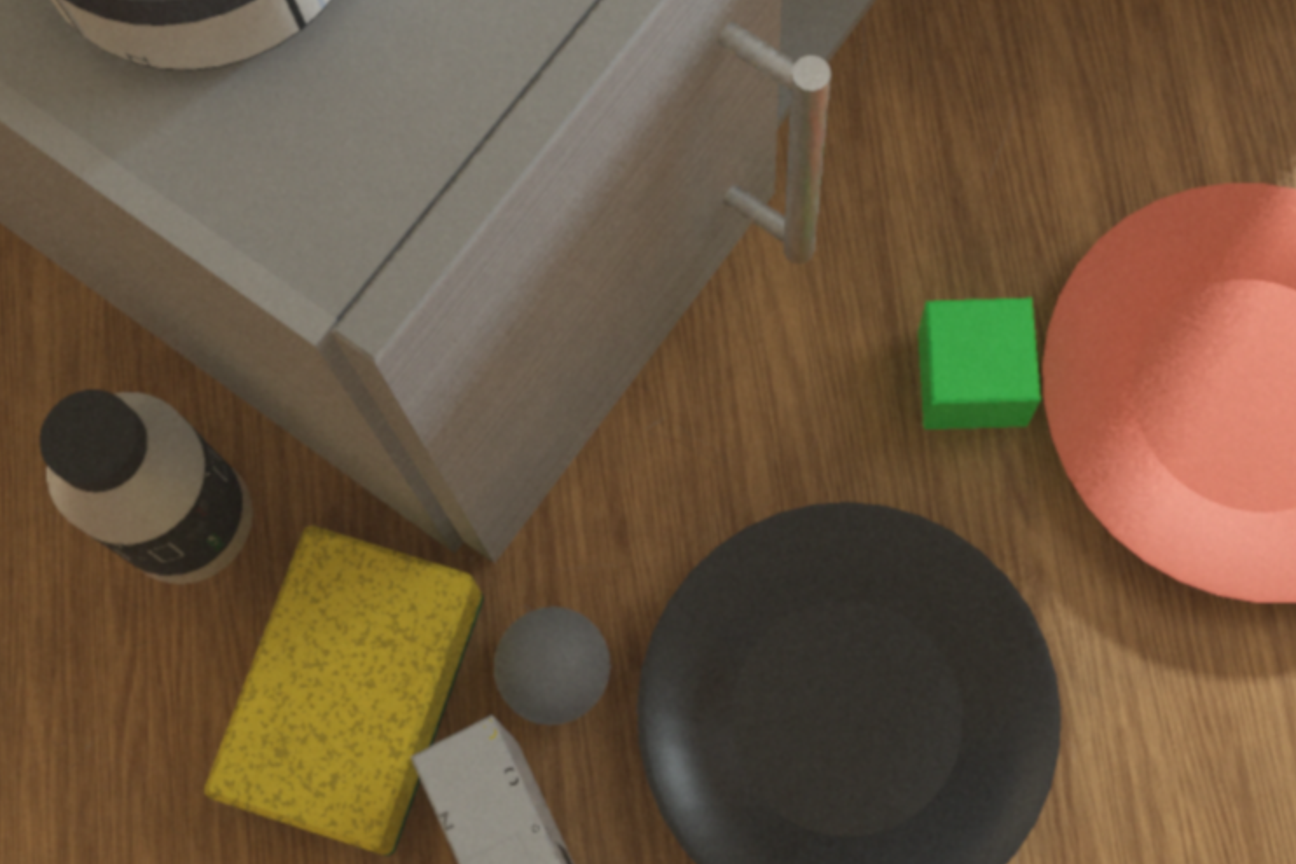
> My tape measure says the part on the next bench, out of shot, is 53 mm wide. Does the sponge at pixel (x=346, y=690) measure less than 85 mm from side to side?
Yes.
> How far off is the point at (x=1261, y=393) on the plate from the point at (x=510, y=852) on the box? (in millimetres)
Approximately 320 mm.
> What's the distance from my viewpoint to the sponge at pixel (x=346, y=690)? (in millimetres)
Approximately 697 mm.
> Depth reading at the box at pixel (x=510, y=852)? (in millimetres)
Approximately 638 mm.
